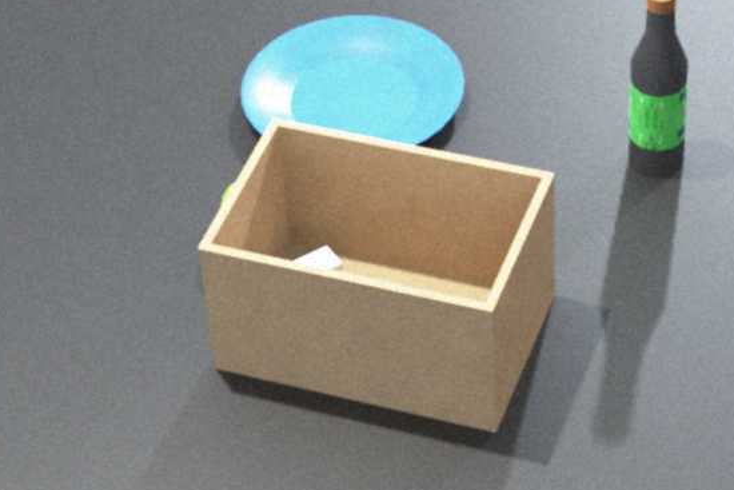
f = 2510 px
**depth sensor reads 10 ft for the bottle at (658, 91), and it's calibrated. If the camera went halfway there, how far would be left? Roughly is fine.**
5 ft

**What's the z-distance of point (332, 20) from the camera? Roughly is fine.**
11 ft

